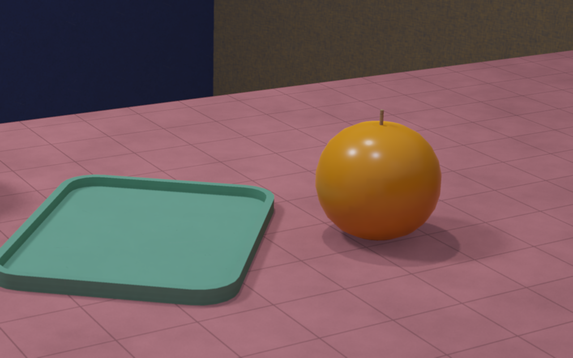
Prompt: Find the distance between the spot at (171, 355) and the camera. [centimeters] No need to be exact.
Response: about 70 cm

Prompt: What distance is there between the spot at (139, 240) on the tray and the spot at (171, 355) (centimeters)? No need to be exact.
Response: about 16 cm

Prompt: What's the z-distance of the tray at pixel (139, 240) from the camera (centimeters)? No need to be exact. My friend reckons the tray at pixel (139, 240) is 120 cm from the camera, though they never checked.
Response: about 85 cm

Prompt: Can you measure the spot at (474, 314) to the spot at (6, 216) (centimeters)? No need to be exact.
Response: about 33 cm

